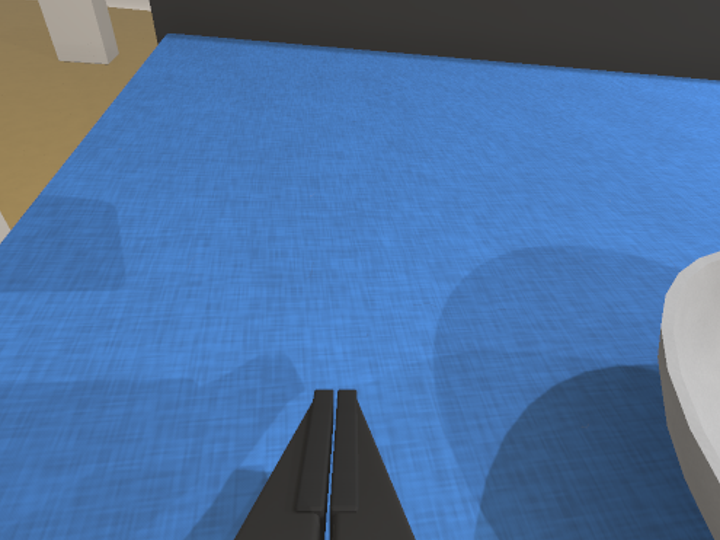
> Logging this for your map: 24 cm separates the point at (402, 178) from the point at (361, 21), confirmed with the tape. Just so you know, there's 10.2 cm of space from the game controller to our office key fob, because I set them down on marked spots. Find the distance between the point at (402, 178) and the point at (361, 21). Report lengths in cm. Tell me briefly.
The answer is 24 cm.
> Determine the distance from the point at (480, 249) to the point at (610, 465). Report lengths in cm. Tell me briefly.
8.6 cm
